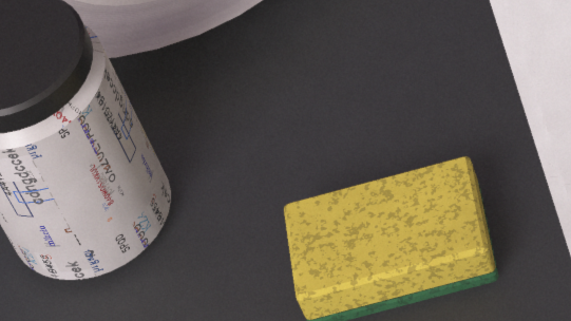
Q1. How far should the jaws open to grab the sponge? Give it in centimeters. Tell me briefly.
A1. Just about 6 cm.

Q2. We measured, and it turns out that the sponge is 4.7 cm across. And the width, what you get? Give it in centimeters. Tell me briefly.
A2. 4.7 cm

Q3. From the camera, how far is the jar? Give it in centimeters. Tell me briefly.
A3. 91.2 cm.

